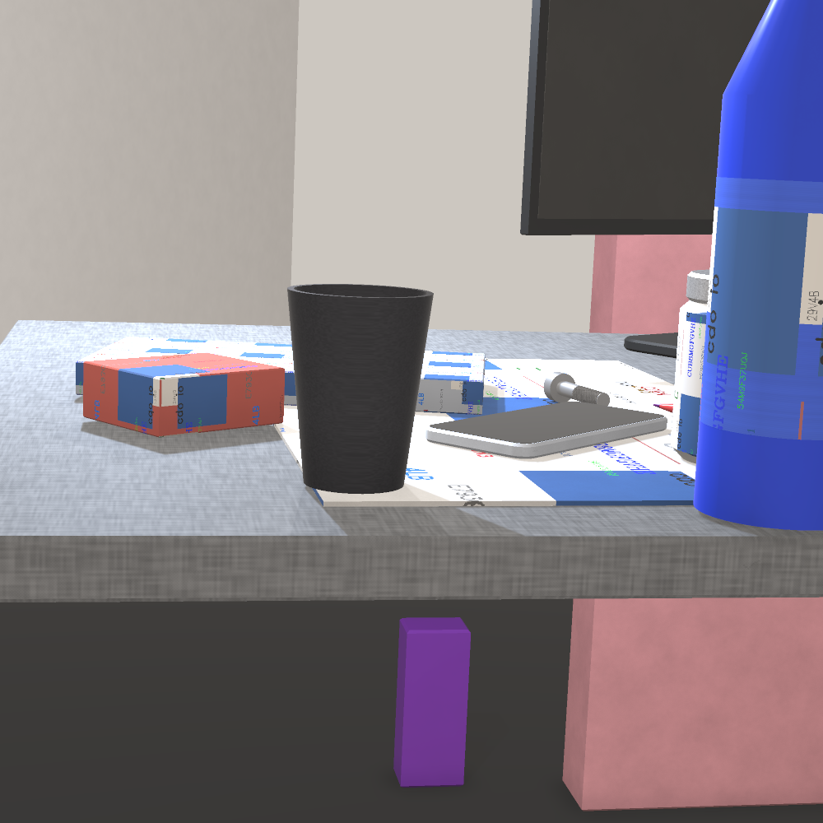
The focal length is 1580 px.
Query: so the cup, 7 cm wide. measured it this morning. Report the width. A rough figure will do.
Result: 7 cm
